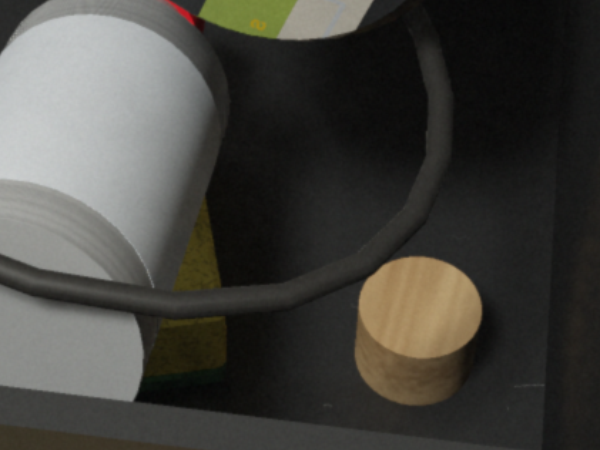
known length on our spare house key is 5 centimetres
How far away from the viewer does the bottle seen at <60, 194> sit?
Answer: It's roughly 38.4 centimetres from the lens.
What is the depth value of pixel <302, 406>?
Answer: Its depth is about 50.5 centimetres.
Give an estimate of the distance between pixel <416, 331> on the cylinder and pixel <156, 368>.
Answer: About 6.7 centimetres, straight-line.
